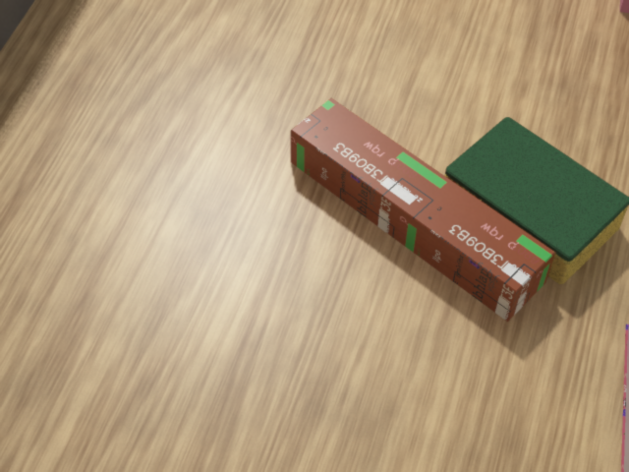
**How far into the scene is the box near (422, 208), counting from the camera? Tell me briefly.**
Approximately 75.8cm.

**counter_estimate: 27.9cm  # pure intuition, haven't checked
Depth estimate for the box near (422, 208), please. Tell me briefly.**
Close to 75.8cm.

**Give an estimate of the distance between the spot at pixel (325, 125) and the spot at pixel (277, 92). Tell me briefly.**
approx 8.3cm

